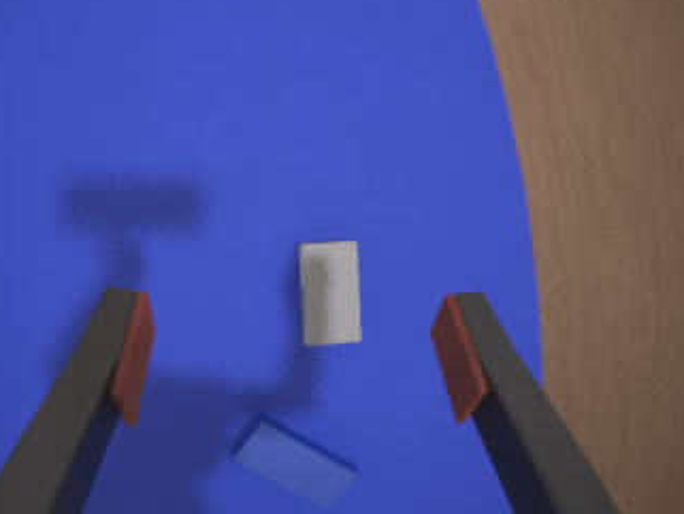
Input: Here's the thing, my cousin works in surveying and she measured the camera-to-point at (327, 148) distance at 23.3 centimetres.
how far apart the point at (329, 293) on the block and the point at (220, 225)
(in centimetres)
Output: 6.3 centimetres.
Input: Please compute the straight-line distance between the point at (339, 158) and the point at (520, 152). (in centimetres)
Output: 113.5 centimetres.
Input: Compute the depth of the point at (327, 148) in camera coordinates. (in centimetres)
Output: 23.3 centimetres.
